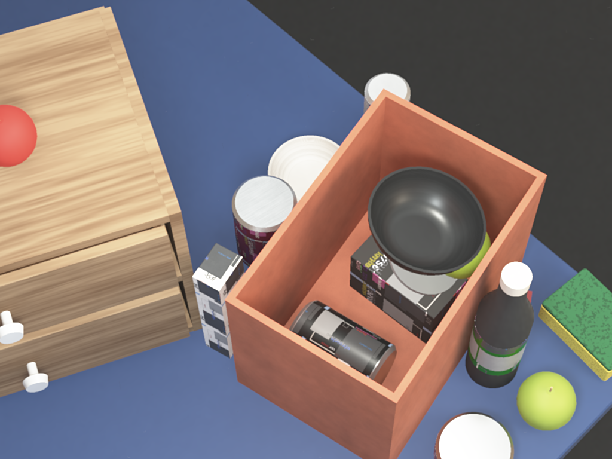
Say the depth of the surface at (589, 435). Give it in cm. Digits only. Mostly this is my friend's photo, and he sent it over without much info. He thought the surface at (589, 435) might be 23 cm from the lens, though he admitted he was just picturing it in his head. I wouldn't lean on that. 221
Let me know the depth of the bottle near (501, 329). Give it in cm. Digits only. 139
